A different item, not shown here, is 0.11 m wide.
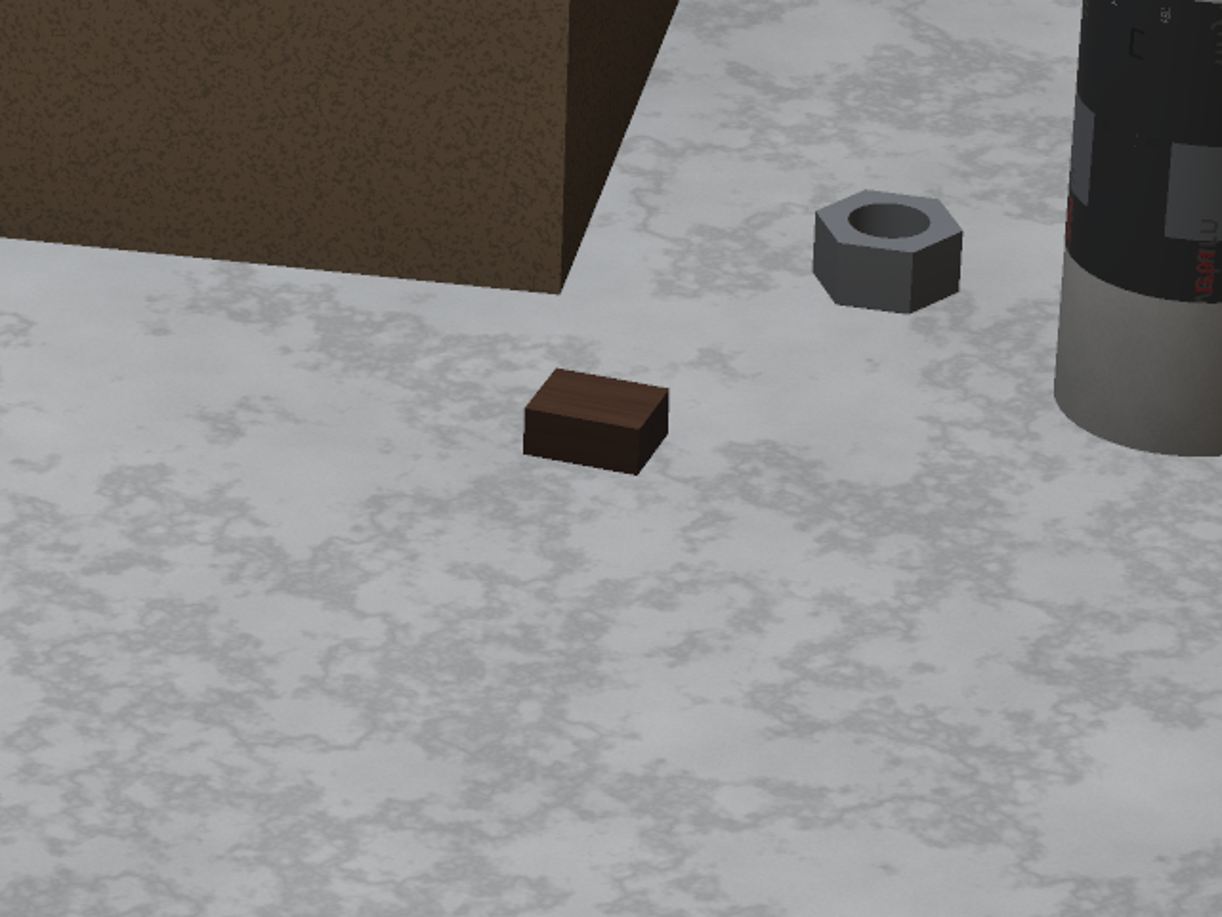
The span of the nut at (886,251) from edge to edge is 0.04 m.
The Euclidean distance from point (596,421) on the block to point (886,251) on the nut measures 0.11 m.
